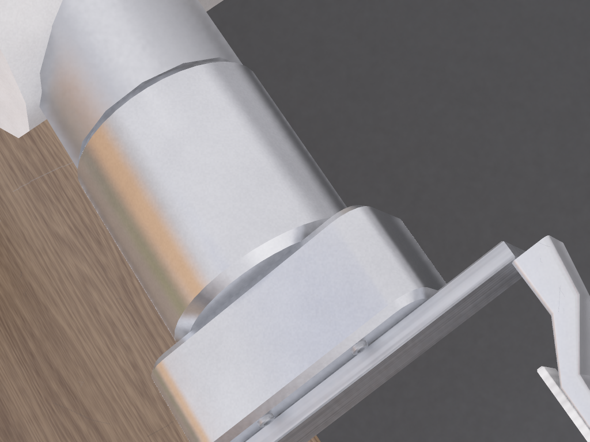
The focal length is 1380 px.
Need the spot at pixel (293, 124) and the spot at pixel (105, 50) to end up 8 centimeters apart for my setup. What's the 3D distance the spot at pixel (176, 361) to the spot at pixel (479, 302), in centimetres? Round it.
Somewhere around 9 centimeters.
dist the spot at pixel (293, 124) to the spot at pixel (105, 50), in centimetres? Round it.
It comes to 122 centimeters.
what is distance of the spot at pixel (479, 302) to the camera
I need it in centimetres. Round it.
The camera is 38 centimeters from the spot at pixel (479, 302).
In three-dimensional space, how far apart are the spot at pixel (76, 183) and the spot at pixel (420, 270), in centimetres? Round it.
approx 42 centimeters
